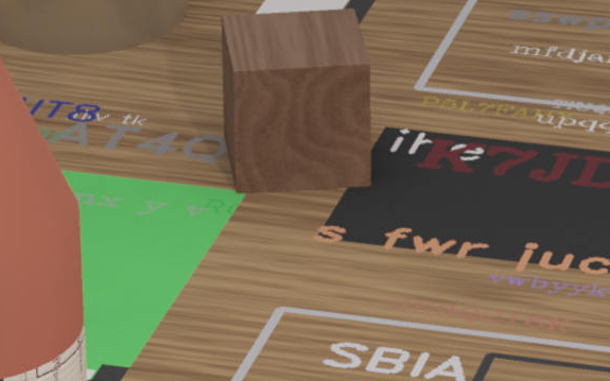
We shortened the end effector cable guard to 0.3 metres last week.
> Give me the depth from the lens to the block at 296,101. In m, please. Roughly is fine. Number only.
1.7
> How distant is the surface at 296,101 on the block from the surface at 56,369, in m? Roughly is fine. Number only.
0.4
